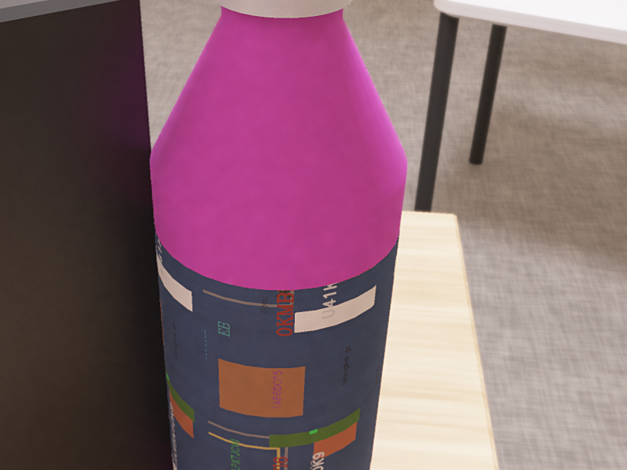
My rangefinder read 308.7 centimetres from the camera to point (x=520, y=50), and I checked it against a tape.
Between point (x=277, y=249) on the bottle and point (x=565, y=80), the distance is 282.5 centimetres.
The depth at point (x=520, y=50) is 308.7 centimetres.
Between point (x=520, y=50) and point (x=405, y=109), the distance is 71.2 centimetres.
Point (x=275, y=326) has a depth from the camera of 25.6 centimetres.
